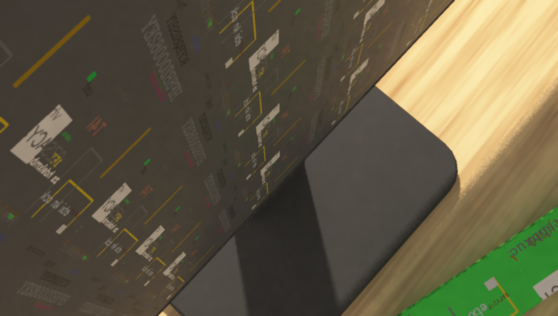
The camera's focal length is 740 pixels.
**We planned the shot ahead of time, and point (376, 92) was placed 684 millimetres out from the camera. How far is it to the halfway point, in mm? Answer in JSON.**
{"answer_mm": 342}

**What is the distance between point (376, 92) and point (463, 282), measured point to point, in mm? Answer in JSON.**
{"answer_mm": 192}

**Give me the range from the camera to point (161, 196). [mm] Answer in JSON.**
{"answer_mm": 337}

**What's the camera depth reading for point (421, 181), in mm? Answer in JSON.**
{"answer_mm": 661}

